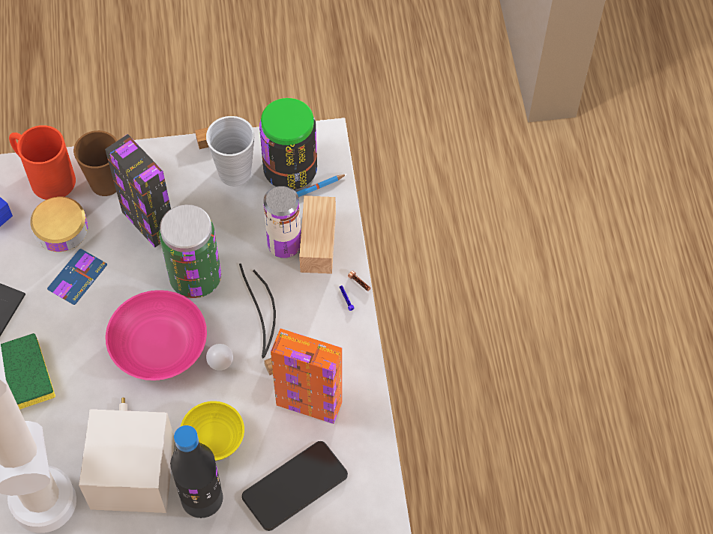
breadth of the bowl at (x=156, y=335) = 0.15 m
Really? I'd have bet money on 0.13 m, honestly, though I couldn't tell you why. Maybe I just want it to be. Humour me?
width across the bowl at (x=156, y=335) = 0.15 m
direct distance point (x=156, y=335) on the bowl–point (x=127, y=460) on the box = 0.26 m
